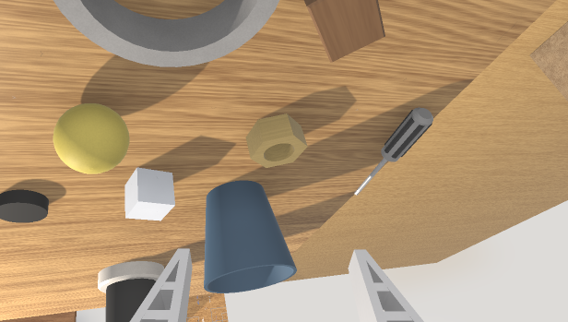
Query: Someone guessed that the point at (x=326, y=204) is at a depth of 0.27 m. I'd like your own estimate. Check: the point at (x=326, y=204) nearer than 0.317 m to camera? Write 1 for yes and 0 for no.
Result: 0
